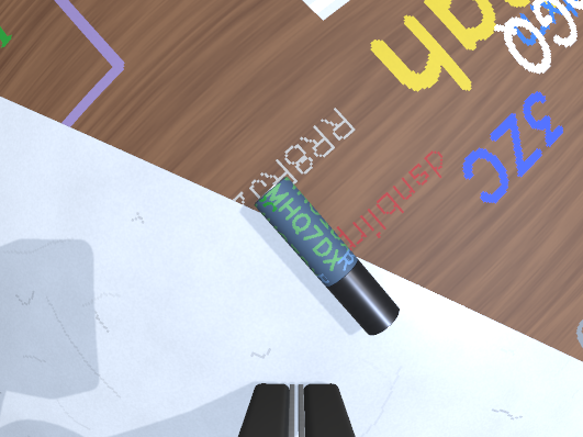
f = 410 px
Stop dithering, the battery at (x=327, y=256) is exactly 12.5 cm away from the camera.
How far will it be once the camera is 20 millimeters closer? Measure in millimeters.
105
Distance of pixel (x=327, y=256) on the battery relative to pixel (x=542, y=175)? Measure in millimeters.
91
